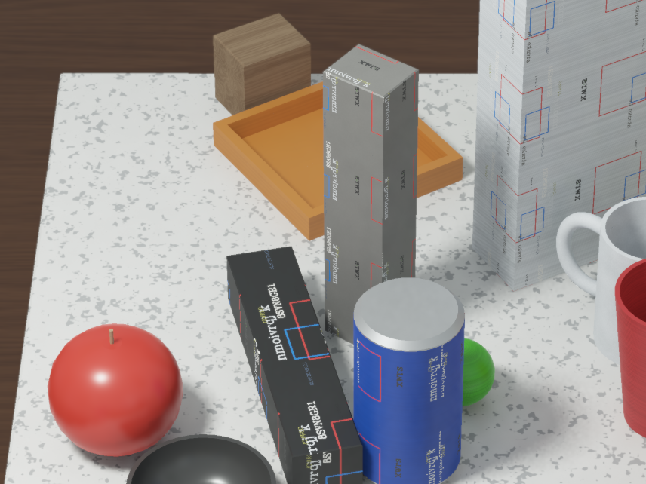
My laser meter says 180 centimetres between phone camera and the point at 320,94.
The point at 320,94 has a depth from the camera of 180 centimetres.
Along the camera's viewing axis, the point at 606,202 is 167 centimetres out.
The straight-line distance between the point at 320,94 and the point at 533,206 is 21 centimetres.
